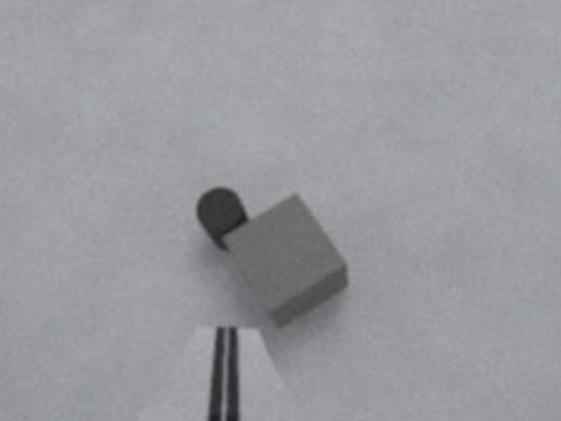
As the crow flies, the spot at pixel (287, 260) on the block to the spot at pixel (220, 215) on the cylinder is 1.9 inches.
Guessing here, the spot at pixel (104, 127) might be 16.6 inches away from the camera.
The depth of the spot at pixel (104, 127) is 15.8 inches.
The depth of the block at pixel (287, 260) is 12 inches.
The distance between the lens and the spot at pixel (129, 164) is 15.3 inches.
